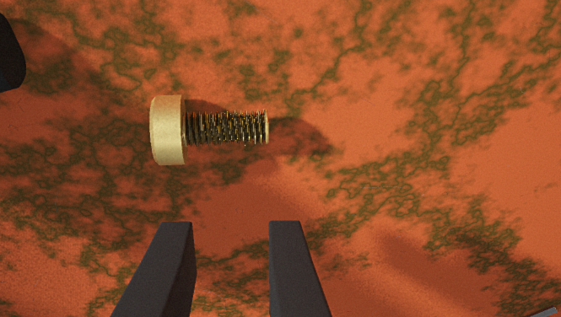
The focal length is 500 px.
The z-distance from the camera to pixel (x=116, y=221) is 0.21 m.
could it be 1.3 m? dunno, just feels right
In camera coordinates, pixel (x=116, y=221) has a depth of 0.21 m.
